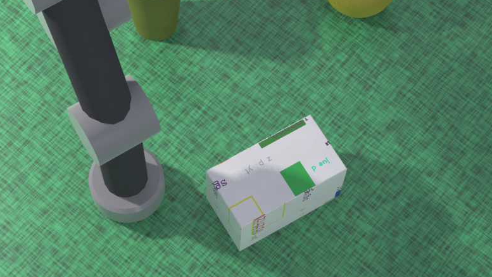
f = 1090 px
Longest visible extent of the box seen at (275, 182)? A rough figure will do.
13 centimeters
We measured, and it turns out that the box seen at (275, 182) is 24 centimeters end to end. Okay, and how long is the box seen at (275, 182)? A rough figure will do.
24 centimeters
